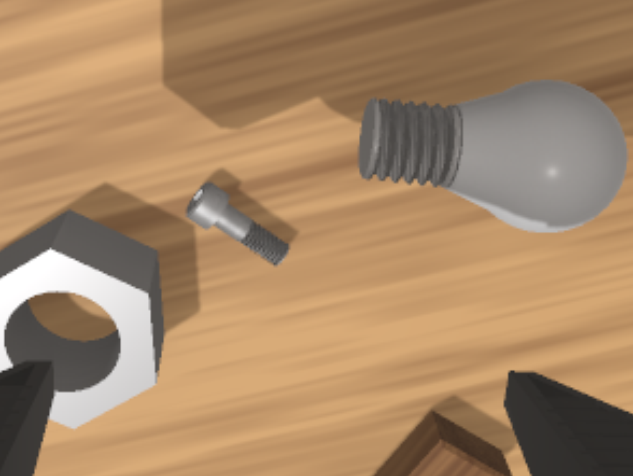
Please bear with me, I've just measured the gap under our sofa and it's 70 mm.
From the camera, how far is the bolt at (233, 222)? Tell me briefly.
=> I'd estimate 185 mm.
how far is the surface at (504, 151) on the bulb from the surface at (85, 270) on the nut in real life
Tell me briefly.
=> Straight line: 86 mm.
